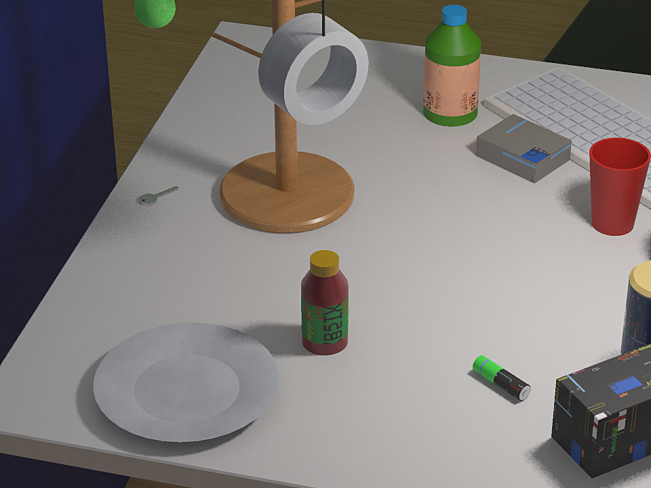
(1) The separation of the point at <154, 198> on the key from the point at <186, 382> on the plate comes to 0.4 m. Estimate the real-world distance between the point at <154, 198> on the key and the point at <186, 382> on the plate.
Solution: 0.4 m
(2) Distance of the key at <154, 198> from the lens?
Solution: 2.54 m
